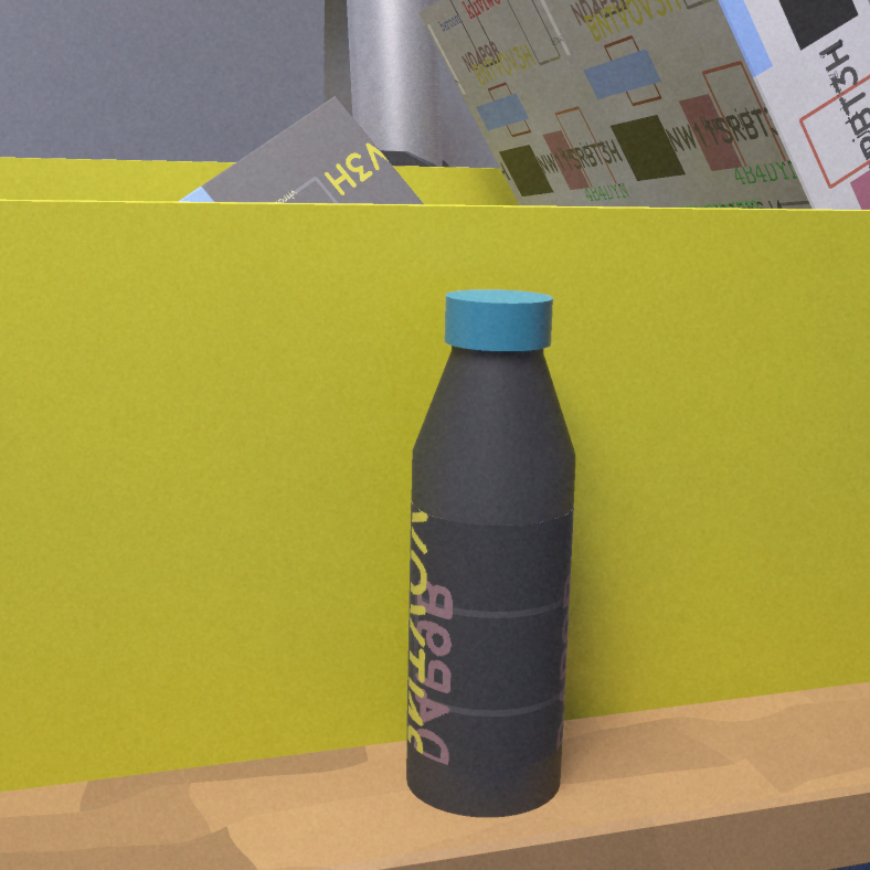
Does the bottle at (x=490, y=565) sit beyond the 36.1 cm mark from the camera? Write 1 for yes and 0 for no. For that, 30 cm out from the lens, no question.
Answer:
0
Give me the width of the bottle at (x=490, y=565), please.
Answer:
3.8 cm
